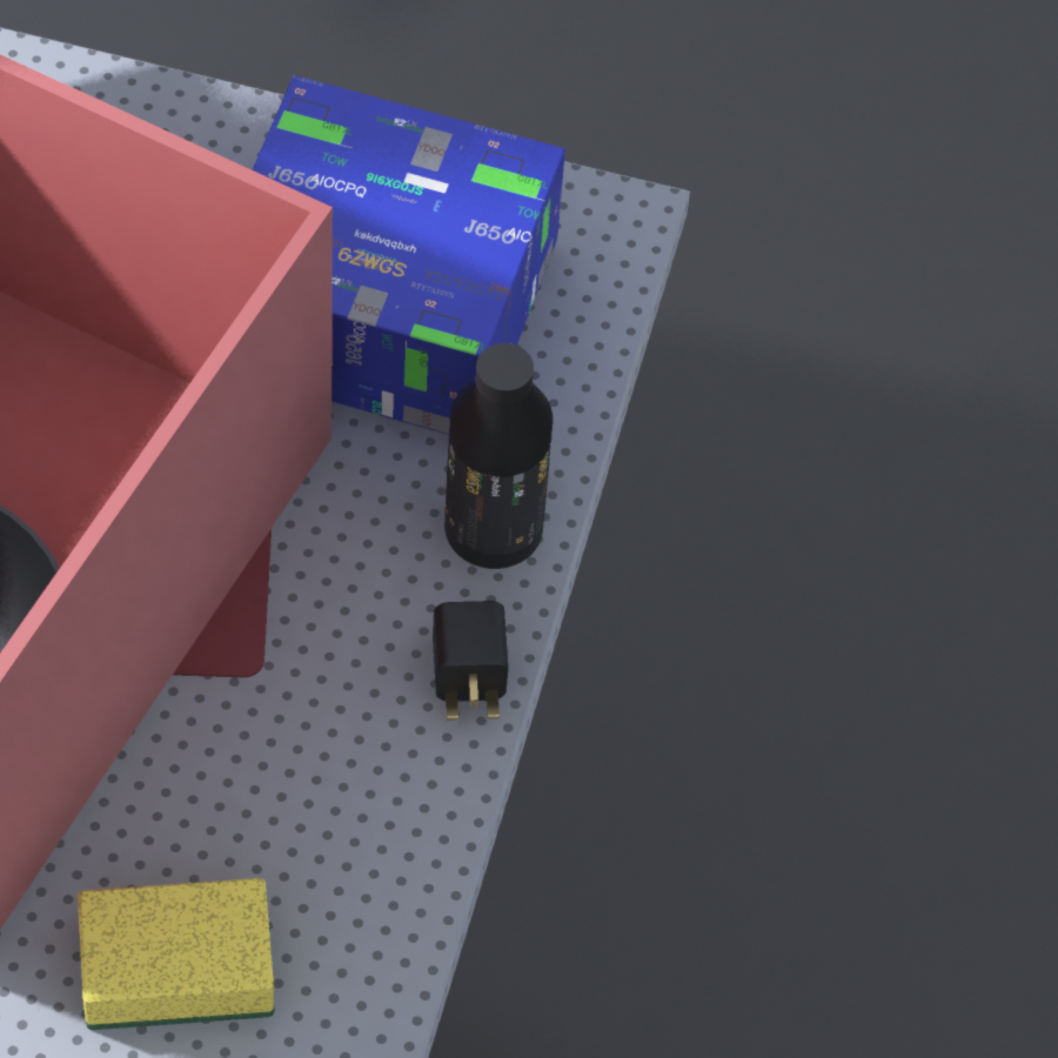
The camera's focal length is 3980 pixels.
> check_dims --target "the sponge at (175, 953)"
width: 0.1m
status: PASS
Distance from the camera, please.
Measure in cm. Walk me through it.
Real span ≈ 10.0 cm (as stated)
Opposite edges: (81, 960), (270, 947)
Span in the image = √((270 - 81)² + (960 - 947)²) = 189 px
Depth = focal length · real span / span in the image = 3980 · 10.0 / 189 = 210.6 cm
